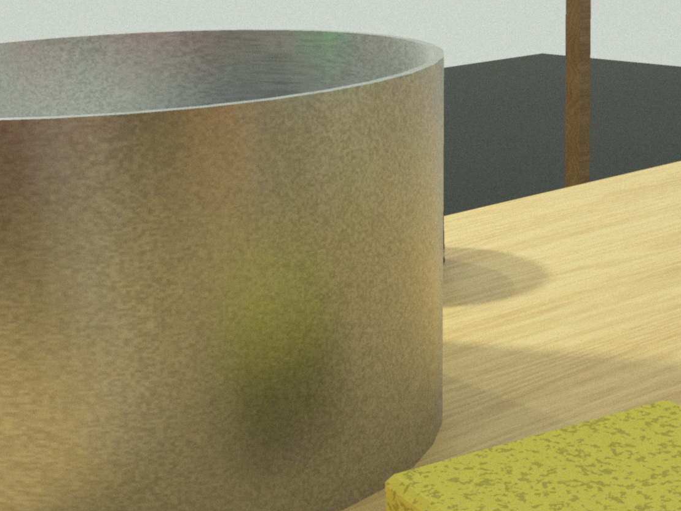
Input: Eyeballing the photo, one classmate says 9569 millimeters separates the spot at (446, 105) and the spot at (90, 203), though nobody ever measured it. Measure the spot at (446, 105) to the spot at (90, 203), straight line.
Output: About 4835 millimeters apart.
